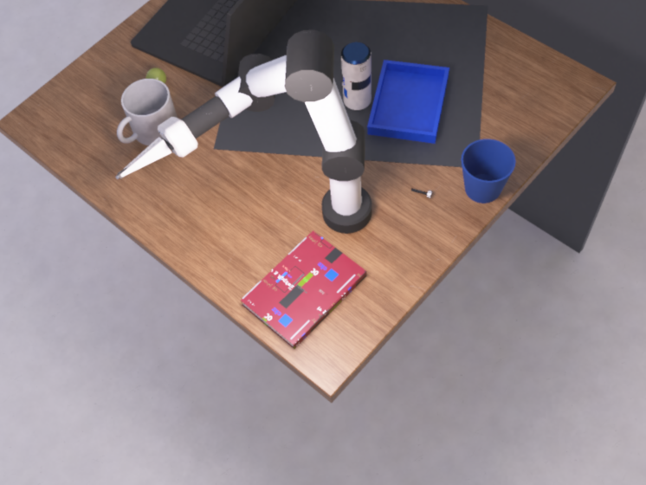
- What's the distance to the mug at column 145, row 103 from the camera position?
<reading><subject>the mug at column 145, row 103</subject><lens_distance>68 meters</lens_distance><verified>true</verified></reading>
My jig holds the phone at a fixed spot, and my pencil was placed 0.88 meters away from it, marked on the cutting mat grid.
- I think there's been a mix-up: it looks like 1.64 meters, not 68 meters.
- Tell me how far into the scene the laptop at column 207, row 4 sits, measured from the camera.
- Approximately 1.78 meters
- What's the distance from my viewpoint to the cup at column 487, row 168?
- Approximately 1.52 meters
